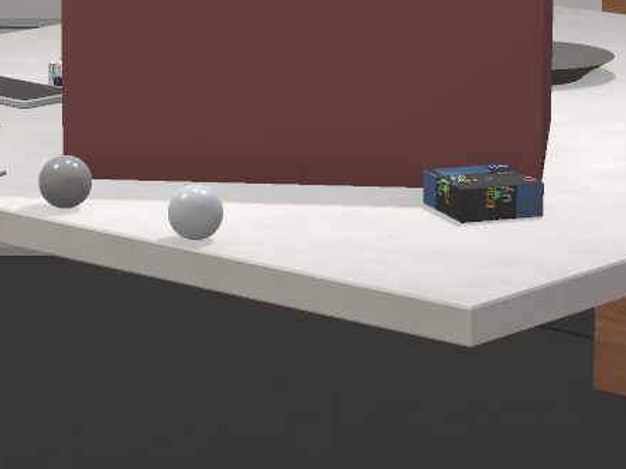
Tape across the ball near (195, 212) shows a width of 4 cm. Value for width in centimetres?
4
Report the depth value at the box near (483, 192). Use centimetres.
249
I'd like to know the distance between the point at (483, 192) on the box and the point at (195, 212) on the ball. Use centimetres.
23
